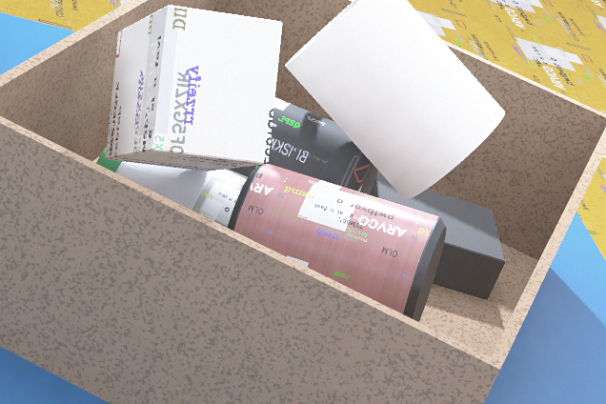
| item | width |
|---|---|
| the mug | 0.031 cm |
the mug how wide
Roughly 7.8 cm. The 0.031 cm figure must have the wrong number or unit.
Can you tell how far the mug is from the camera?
96.2 cm
